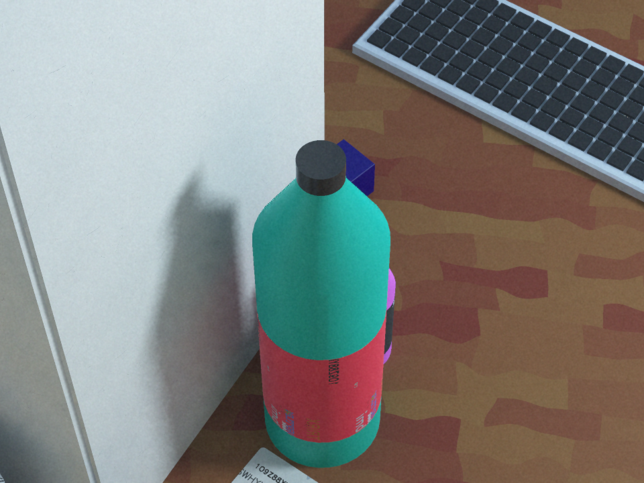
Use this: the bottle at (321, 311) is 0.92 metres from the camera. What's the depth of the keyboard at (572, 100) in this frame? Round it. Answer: 1.29 metres
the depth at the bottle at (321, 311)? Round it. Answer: 0.92 metres
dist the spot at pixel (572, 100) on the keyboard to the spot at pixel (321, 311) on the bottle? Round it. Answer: 0.46 metres
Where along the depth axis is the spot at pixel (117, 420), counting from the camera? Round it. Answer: 0.96 metres
